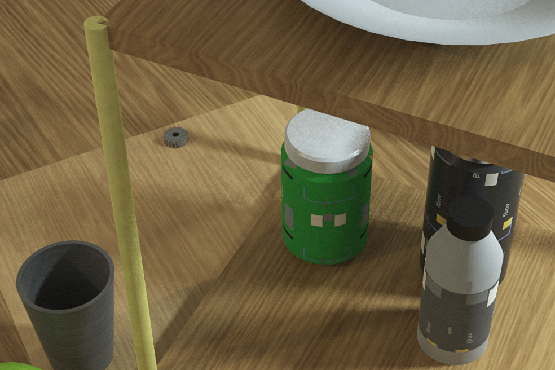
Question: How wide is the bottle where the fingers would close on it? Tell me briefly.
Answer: Around 0.05 m, I'd say.

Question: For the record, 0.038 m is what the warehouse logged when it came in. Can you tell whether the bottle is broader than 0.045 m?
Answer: no

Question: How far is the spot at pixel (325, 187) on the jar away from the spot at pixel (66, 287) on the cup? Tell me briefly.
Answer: 0.153 m

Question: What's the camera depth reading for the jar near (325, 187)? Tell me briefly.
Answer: 0.597 m.

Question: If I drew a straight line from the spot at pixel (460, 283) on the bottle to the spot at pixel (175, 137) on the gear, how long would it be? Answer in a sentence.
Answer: I get 0.266 m.

